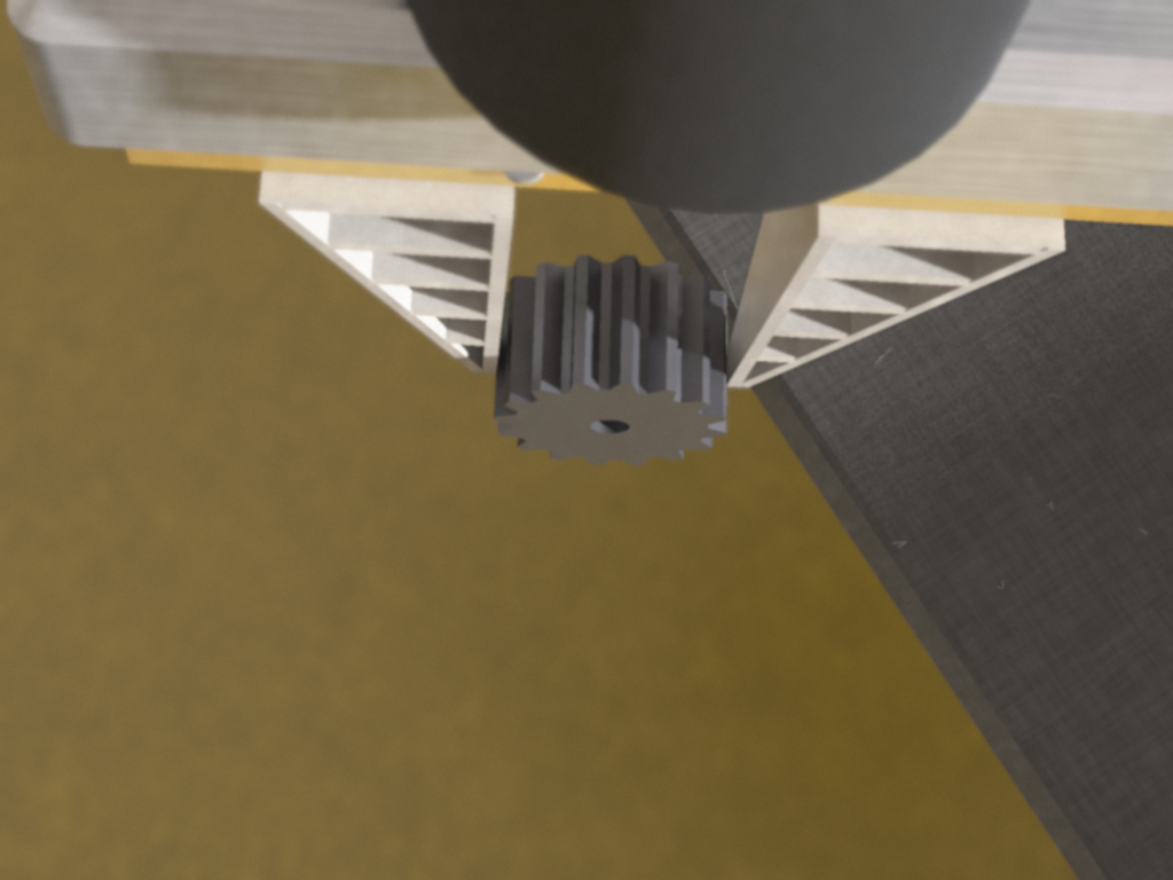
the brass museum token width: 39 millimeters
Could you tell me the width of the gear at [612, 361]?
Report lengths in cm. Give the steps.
Depth ~ 31.1 cm
Opposite edges: (497, 358), (725, 361)
Size in pixels = sqrt((725 - 497)**2 + (361 - 358)**2) = 228 px
Focal length ~ 2040 px
Real size = depth * size in pixels / focal length = 31.1 * 228 / 2040 = 3.5 cm
